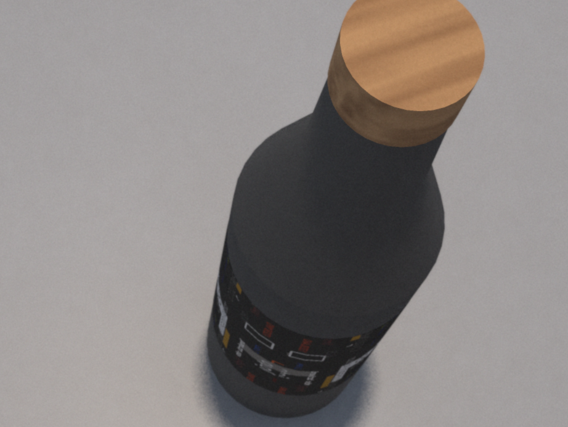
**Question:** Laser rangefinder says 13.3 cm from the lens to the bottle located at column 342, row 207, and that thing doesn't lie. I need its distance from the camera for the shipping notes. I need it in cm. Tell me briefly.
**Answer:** Based on your figure, 13.3 cm.

